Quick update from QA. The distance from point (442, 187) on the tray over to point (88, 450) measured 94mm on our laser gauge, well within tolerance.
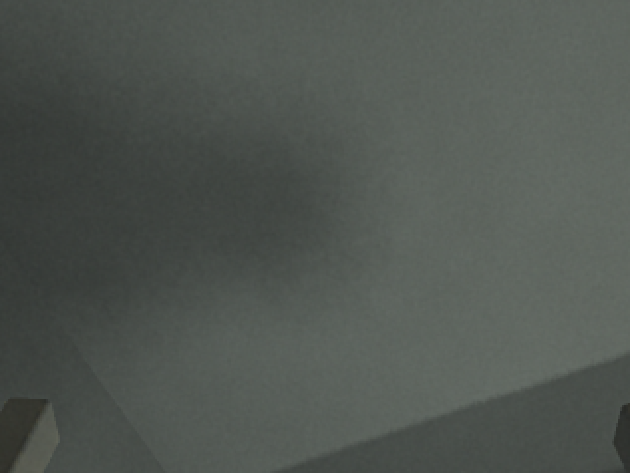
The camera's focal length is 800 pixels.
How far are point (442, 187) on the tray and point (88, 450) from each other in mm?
The 3D distance between point (442, 187) on the tray and point (88, 450) comes to 94mm.
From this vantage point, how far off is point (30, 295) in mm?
The distance between the lens and point (30, 295) is 175mm.
